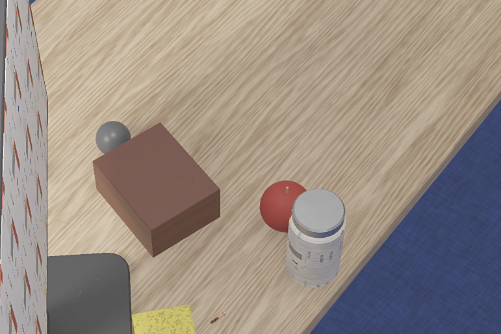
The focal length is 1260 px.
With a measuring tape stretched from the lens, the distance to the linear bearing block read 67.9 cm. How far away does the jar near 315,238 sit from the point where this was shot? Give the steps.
Actual span ≈ 5.9 cm
Endpoints: (288, 234), (342, 242)
Apparent span = √((342 − 288)² + (242 − 234)²) = 55 px
Distance from the camera = focal length × actual span ÷ apparent span = 1260 × 5.9 ÷ 55 = 135.2 cm
